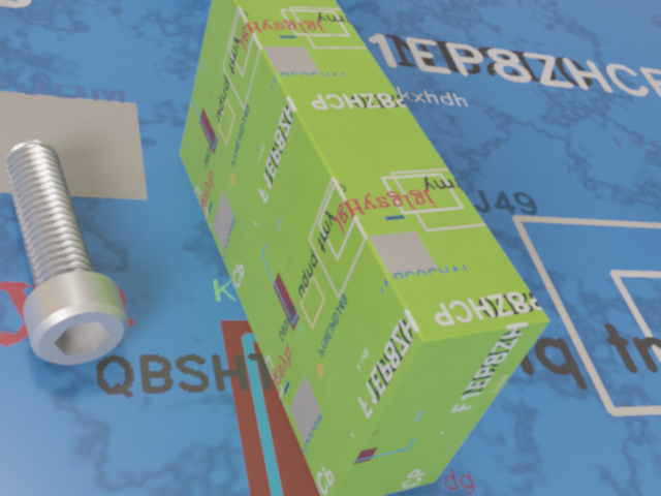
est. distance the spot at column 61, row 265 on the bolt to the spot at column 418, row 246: 12 centimeters
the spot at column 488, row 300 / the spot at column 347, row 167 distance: 6 centimeters
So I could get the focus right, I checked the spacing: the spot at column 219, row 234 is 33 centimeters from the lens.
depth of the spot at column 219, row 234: 33 centimeters
